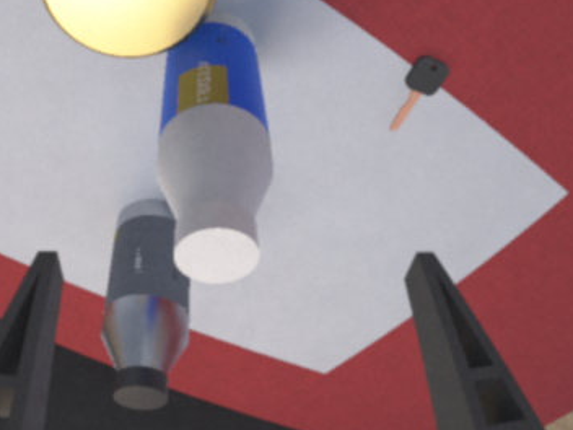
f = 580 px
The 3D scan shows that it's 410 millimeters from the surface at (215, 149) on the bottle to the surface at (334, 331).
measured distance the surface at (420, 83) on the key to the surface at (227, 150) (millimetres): 201
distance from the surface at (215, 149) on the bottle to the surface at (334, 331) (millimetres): 410
